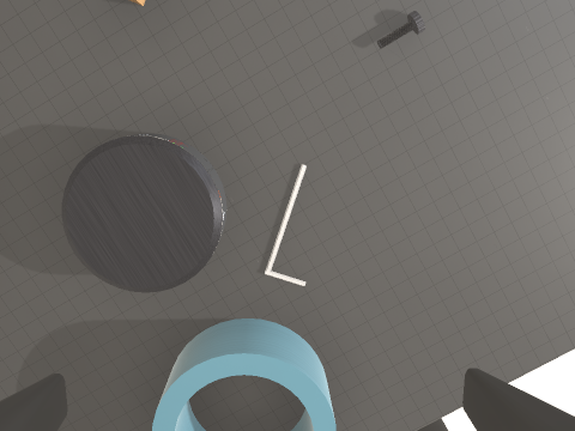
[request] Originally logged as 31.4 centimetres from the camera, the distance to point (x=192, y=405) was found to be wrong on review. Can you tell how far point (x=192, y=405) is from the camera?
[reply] The depth is 33.4 centimetres.
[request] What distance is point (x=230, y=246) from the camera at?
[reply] The camera is 31.5 centimetres from point (x=230, y=246).
